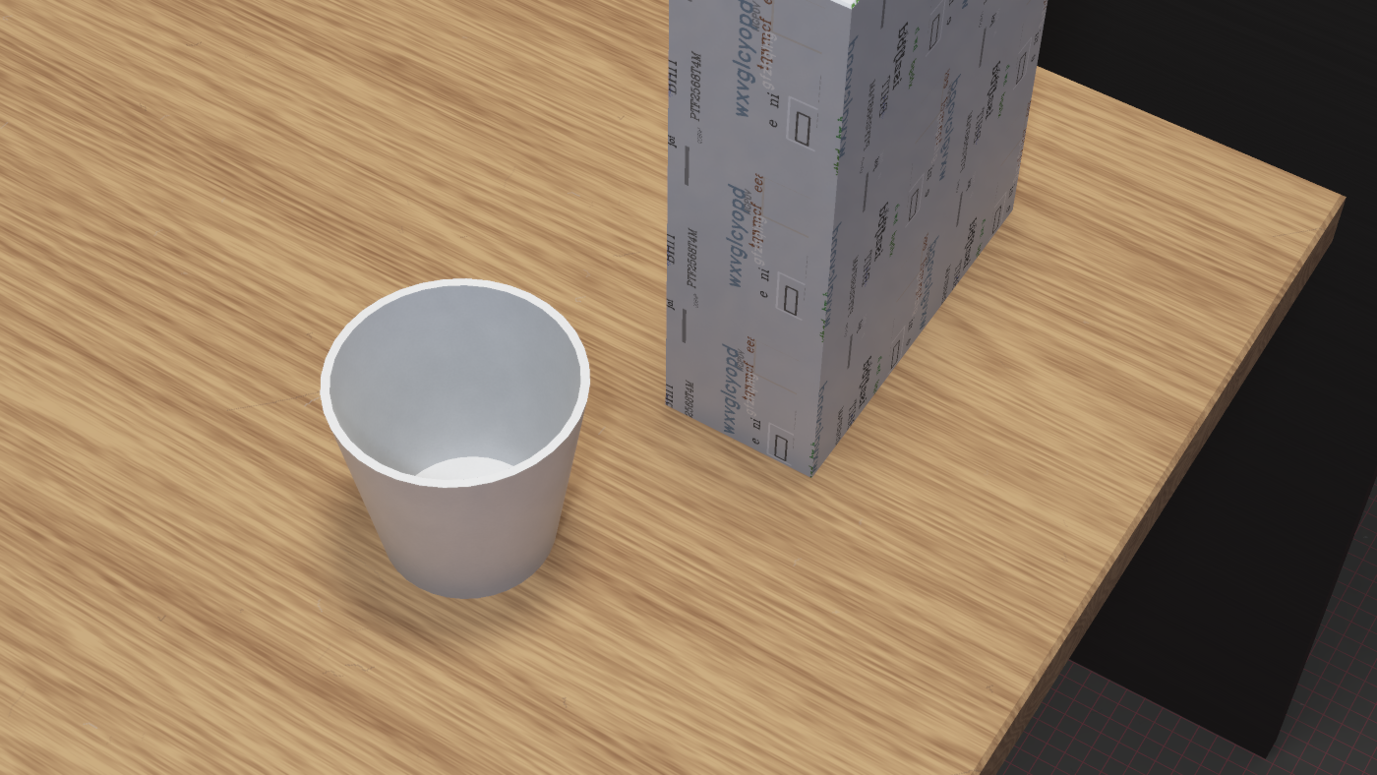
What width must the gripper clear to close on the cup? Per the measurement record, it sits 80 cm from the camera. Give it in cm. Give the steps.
Distance = 80.0 cm, as given
Edges: (356, 483), (589, 379)
Size in pixels = √((589 - 356)² + (483 - 379)²) = 255 px
Focal length ≈ 2480 px
True size = distance · size in pixels / focal length = 80.0 · 255 / 2480 = 8.2 cm
